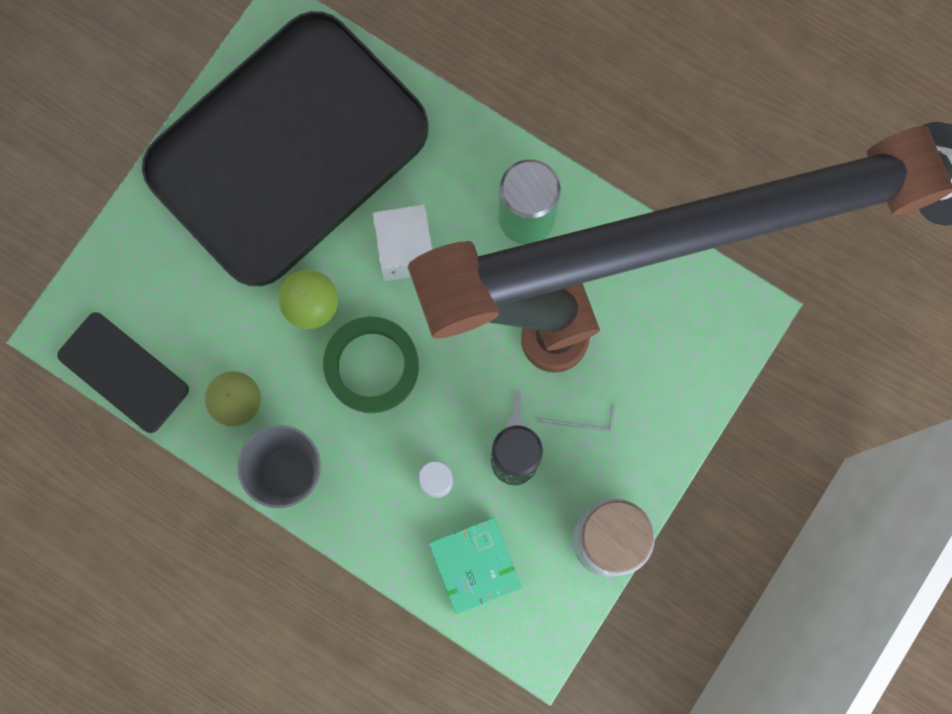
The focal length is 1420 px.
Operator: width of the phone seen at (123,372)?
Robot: 7 cm.
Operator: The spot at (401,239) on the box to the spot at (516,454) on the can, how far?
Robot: 29 cm.
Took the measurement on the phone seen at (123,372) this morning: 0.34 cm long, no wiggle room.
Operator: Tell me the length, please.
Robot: Roughly 15 cm. The 0.34 cm figure must have the wrong number or unit.
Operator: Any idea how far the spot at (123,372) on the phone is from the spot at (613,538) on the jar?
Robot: 59 cm.
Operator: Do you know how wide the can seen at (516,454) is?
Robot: 5 cm.
